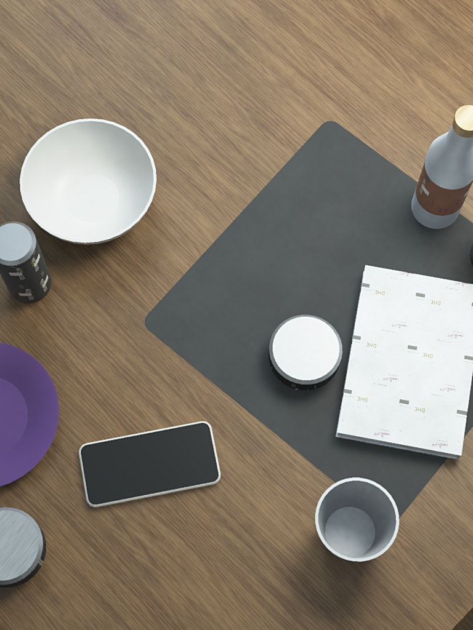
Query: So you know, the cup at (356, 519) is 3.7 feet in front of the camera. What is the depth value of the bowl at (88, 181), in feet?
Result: 4.1 feet
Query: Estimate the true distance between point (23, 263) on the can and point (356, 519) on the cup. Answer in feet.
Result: 1.2 feet
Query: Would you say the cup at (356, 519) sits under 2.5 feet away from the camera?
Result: No
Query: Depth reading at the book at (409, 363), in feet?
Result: 3.8 feet
